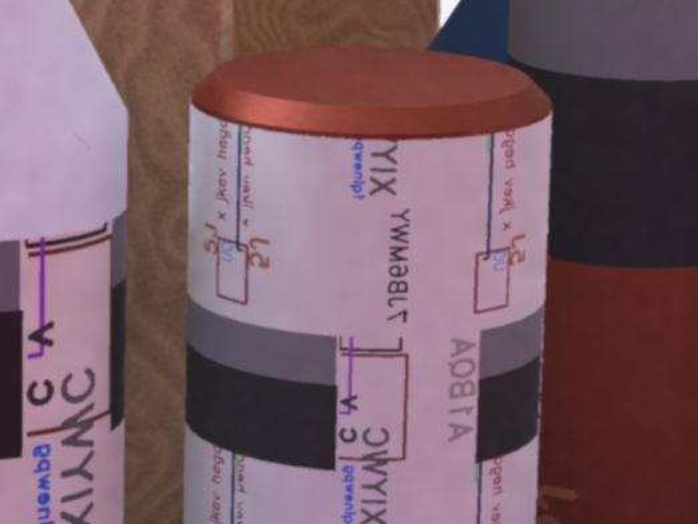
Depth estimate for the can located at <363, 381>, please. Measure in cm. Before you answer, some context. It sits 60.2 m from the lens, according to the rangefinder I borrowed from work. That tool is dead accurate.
Roughly 60.2 centimeters. The 60.2 m figure must have the wrong number or unit.
